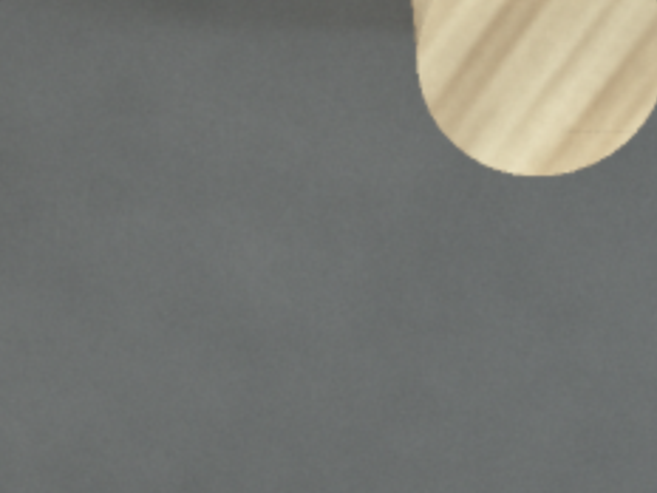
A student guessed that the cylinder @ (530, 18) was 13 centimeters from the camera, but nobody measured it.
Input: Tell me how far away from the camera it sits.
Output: Relative to the camera, the cylinder @ (530, 18) sits at a depth of 16 centimeters.
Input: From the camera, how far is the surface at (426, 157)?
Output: Measured from the camera, the surface at (426, 157) is 24 centimeters away.
